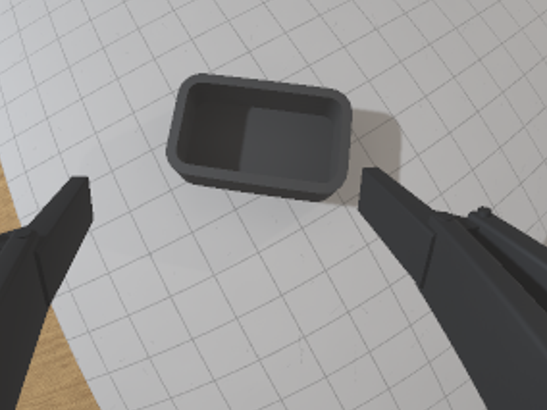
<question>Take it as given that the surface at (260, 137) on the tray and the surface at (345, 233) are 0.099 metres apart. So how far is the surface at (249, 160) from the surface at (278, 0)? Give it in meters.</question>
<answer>0.151 metres</answer>
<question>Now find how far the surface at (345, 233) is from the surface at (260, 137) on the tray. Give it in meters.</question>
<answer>0.099 metres</answer>
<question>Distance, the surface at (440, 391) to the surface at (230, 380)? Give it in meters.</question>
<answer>0.167 metres</answer>
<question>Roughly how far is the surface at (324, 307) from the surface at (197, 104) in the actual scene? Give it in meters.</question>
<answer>0.185 metres</answer>
